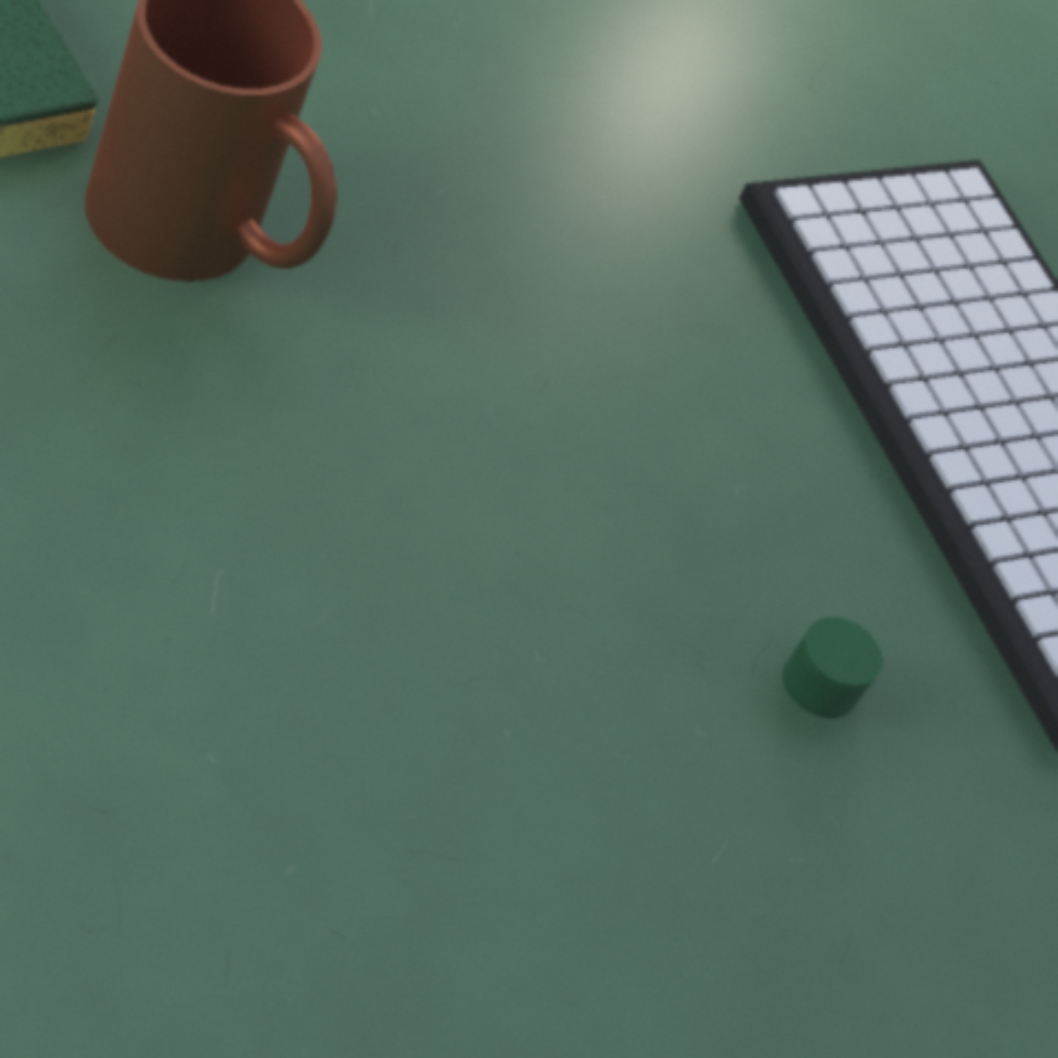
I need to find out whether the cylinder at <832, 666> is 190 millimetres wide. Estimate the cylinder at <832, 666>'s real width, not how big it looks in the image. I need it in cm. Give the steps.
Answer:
Distance ≈ 106.4 cm
Endpoints: (798, 644), (865, 690)
Size in the image = √((865 - 798)² + (690 - 644)²) = 81 px
Focal length ≈ 2770 px
Real size = distance · size in the image / focal length = 106.4 · 81 / 2770 = 3.1 cm
